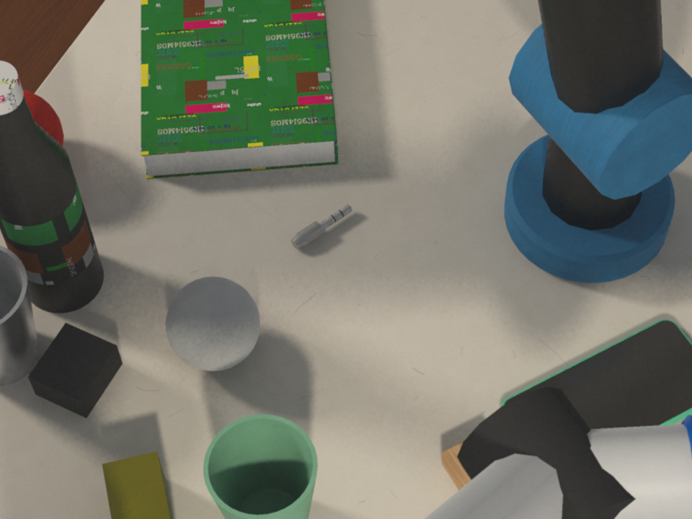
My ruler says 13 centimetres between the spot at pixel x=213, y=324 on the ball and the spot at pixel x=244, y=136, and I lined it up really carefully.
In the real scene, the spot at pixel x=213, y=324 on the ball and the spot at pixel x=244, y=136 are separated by 13 centimetres, point to point.
